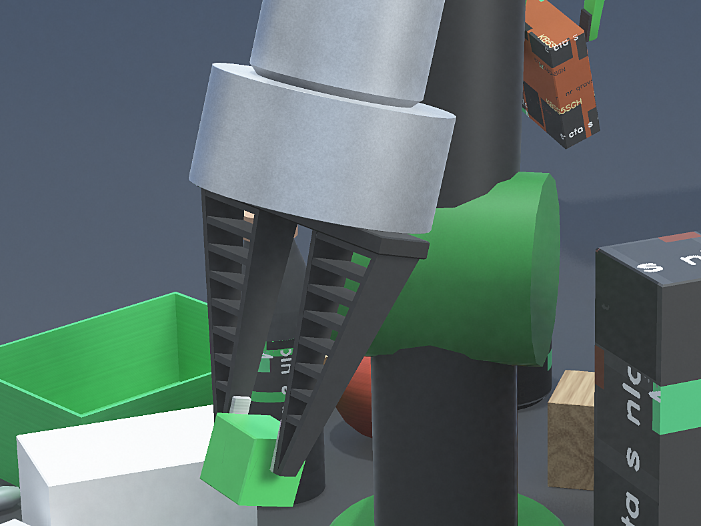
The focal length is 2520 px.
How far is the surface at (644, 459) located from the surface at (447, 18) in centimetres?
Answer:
approximately 21.7 cm
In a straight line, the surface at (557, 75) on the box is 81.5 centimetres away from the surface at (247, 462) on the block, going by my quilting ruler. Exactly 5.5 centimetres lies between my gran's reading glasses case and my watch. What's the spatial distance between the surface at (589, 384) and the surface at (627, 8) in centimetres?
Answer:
approximately 101.5 cm
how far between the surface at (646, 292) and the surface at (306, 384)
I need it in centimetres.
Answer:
approximately 22.1 cm
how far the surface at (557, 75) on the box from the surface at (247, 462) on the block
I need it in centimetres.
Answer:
81.5 cm
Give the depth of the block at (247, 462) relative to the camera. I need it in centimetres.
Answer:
approximately 76.5 cm
